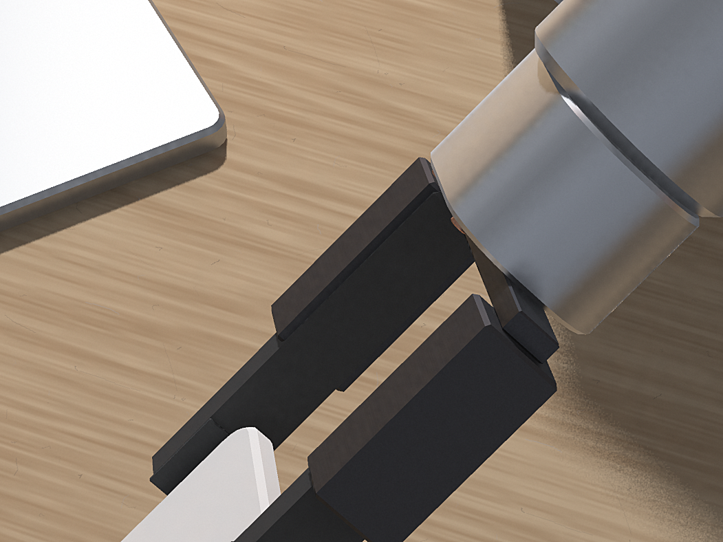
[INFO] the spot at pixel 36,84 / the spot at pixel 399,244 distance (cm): 46.9
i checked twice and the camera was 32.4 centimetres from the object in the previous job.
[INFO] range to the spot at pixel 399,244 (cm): 86.5
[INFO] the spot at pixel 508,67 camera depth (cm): 131.8
